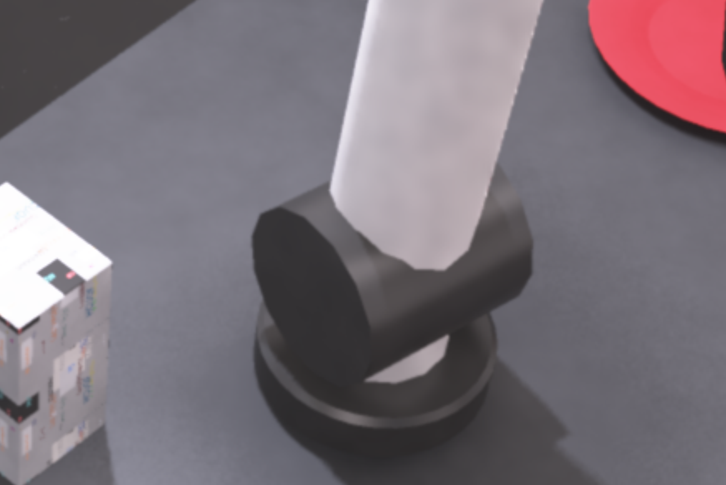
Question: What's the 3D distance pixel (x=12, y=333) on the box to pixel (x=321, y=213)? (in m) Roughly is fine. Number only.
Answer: 0.18

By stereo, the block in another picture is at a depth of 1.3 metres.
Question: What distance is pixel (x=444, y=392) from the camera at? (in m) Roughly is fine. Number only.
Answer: 1.19

